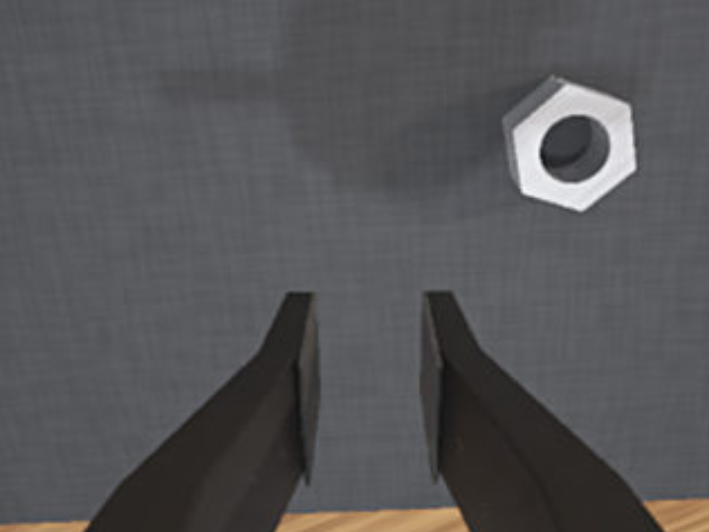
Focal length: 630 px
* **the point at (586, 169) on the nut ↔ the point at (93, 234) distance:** 15.6 cm
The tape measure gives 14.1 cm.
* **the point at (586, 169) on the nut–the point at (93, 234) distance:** 14.1 cm
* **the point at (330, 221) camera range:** 18.3 cm
